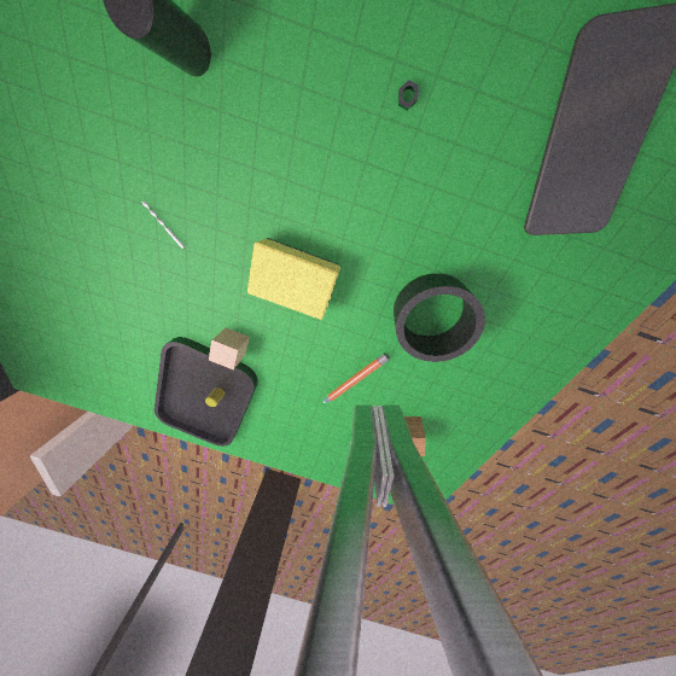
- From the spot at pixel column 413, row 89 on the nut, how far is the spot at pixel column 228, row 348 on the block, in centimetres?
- Close to 33.8 centimetres.
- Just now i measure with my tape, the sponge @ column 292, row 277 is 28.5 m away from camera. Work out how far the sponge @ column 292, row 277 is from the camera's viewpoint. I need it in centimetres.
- About 28.5 centimetres, going by the photo. Is 28.5 m a typo?
